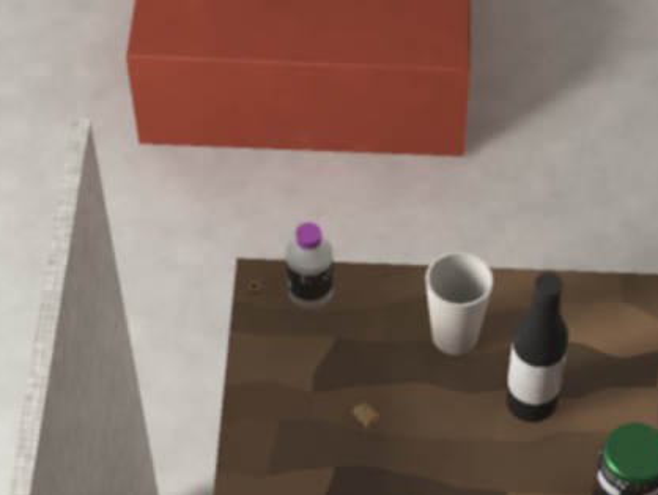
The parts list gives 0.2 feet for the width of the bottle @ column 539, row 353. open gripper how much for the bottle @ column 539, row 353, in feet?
0.2 feet
